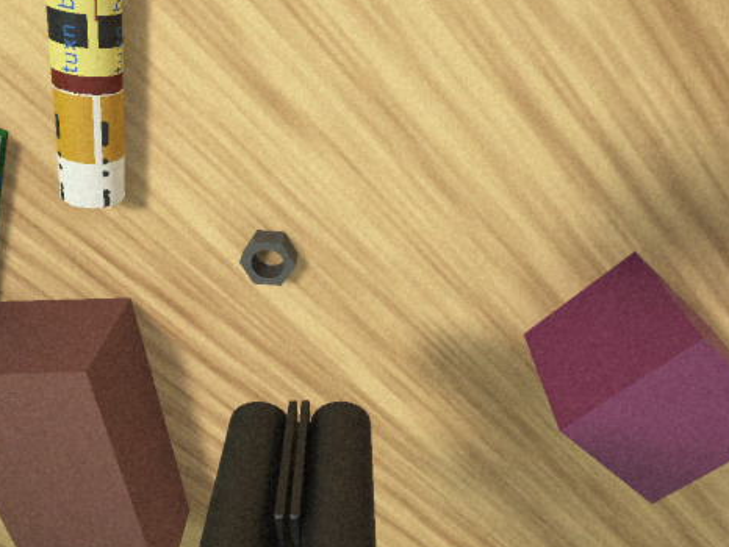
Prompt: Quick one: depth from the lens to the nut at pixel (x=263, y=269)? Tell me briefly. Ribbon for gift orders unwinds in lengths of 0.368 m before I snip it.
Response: Depth: 0.203 m.

